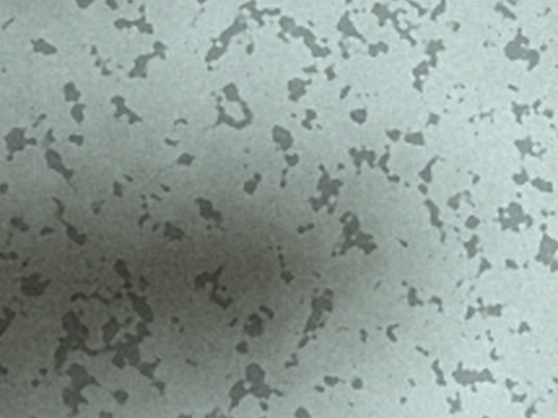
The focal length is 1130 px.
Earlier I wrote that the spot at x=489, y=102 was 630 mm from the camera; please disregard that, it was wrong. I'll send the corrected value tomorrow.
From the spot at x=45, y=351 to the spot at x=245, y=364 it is 51 mm.
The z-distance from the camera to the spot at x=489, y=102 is 322 mm.
